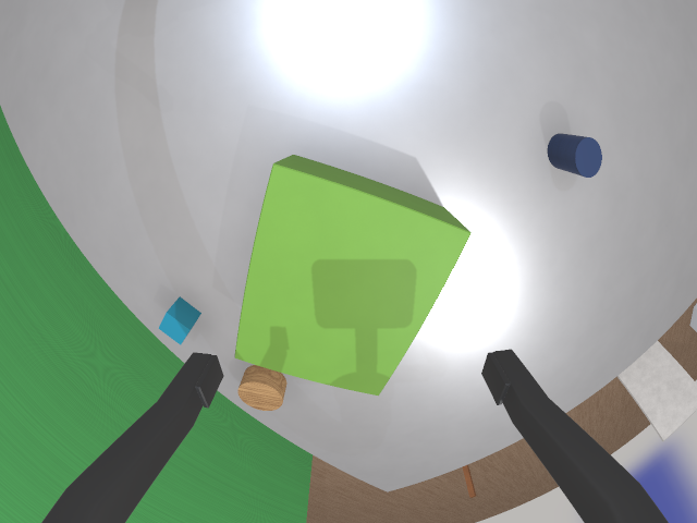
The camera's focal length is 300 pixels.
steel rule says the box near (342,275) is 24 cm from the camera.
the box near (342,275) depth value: 24 cm.
